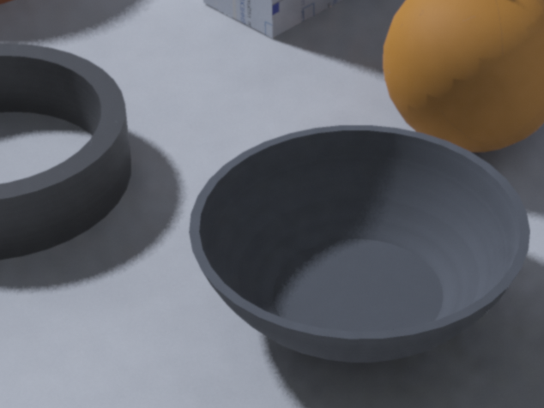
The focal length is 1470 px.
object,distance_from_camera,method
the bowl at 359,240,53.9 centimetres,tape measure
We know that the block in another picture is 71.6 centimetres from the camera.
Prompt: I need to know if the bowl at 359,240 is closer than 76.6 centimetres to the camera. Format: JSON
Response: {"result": true}

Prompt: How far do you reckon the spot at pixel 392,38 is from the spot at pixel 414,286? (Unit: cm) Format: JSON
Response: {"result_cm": 10.6}

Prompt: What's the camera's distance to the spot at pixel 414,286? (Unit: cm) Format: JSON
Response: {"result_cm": 51.8}

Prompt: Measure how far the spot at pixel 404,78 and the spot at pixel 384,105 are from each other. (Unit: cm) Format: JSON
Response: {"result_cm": 5.6}

